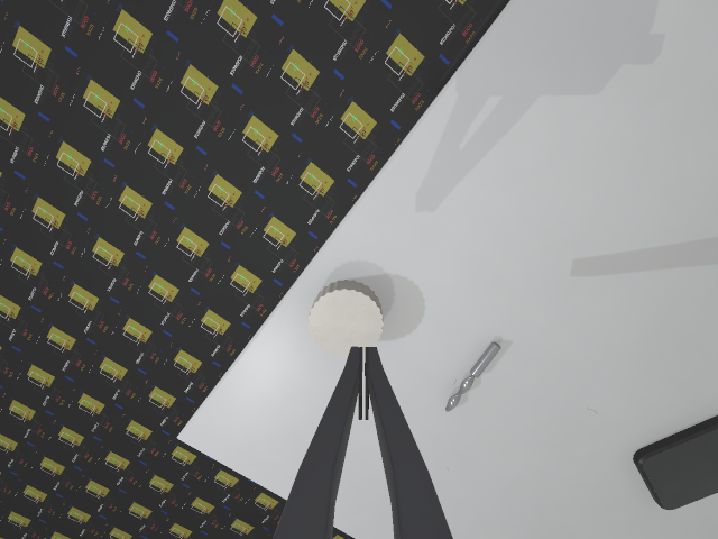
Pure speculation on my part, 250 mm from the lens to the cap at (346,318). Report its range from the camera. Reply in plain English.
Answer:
The scene depth at the cap at (346,318) is 198 mm.
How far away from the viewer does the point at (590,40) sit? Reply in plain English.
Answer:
The range from the camera to the point at (590,40) is 167 mm.
